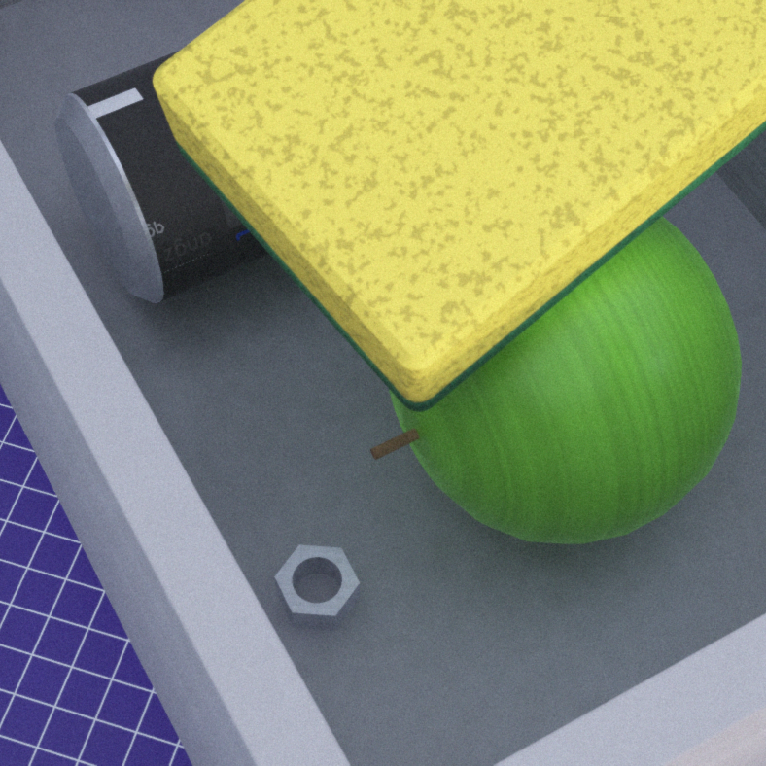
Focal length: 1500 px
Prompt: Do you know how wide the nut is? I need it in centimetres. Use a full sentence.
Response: The span of the nut from edge to edge is 1.8 cm.

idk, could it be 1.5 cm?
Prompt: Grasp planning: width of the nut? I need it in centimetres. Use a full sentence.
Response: The width across the nut works out to 1.8 cm.

